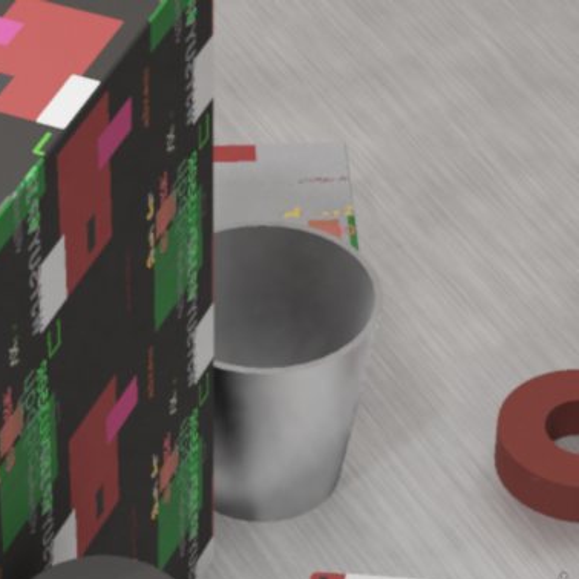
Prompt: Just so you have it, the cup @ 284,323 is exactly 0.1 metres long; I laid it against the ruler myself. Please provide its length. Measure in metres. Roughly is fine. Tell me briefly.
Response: 0.1 metres.

